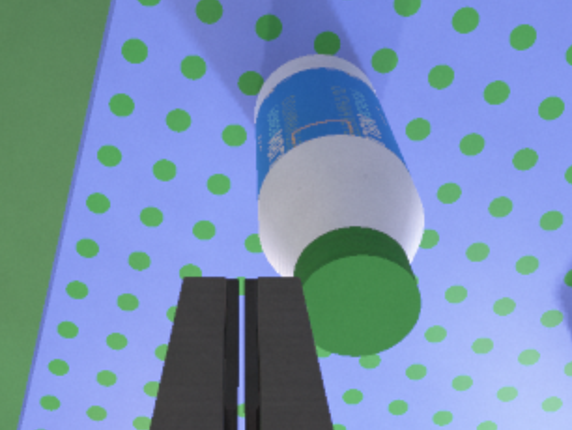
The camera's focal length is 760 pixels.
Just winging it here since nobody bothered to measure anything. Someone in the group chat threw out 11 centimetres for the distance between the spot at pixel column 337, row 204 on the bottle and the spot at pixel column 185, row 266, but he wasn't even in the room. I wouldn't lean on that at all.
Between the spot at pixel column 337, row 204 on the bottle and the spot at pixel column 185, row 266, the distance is 14 centimetres.
